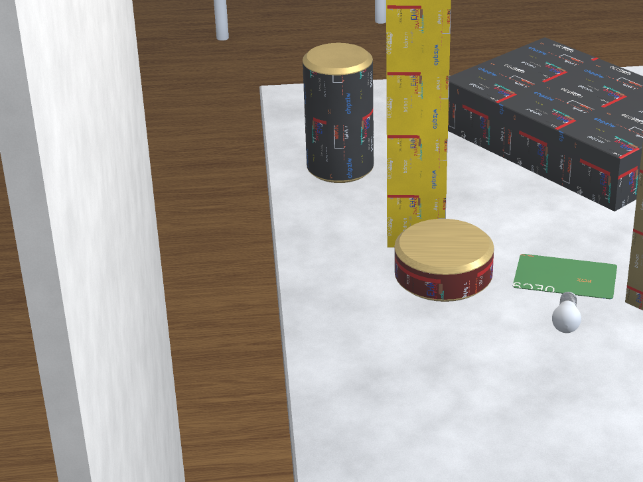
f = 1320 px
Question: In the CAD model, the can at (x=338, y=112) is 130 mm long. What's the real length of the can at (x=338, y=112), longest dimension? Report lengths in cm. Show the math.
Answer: Real span = 13.0 cm (your figure)
There's nothing to calculate: the length is 13.0 cm.
